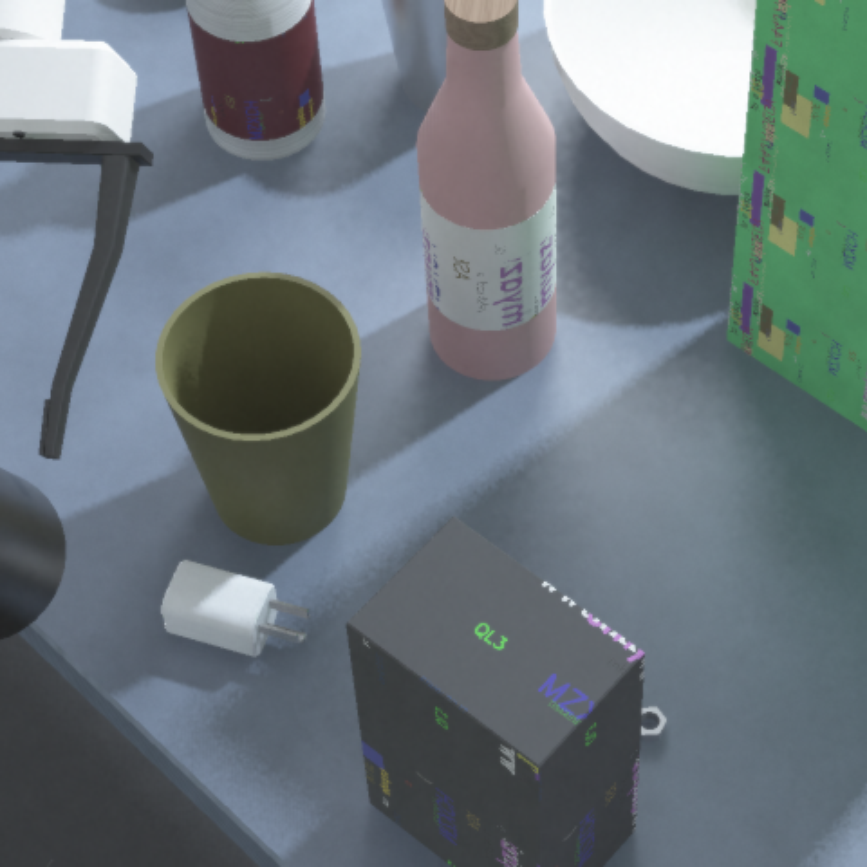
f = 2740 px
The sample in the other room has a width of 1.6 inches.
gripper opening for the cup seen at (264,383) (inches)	3
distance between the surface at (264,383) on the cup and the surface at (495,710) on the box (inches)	11
